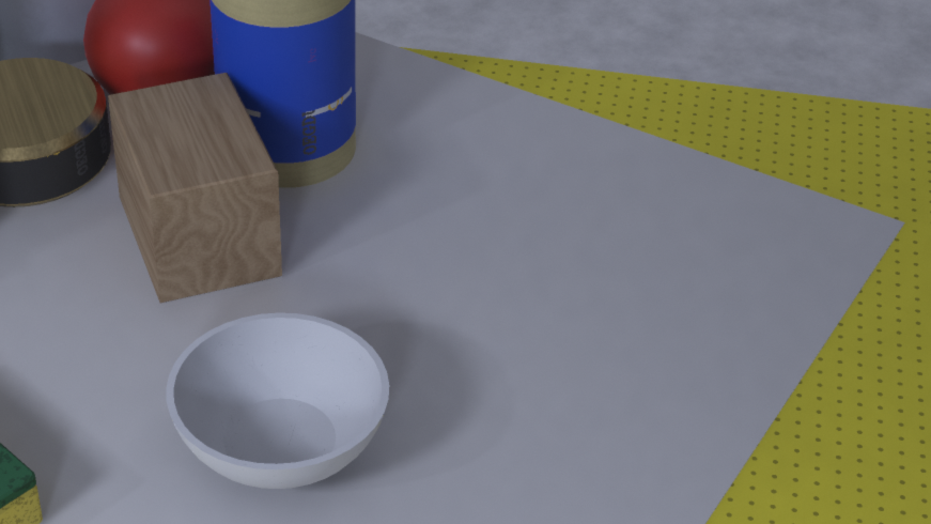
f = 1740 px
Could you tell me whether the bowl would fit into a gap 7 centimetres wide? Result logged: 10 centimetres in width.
Nope
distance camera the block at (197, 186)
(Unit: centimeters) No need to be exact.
Approximately 86 centimetres
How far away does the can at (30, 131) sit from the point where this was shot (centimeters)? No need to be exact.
Approximately 95 centimetres
